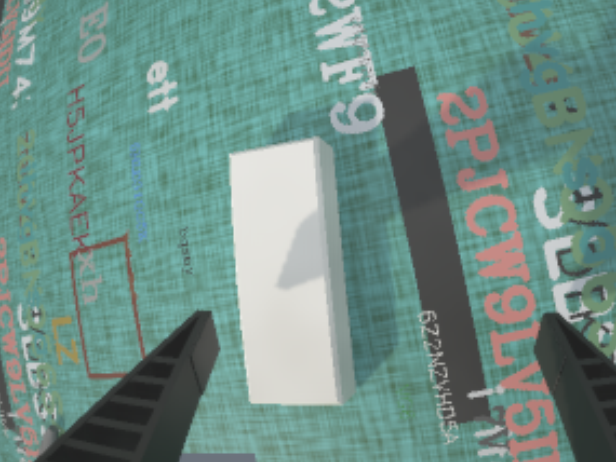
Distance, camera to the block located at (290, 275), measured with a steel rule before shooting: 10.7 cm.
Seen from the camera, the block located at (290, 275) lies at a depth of 10.7 cm.
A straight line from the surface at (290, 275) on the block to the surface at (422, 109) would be 5.3 cm long.
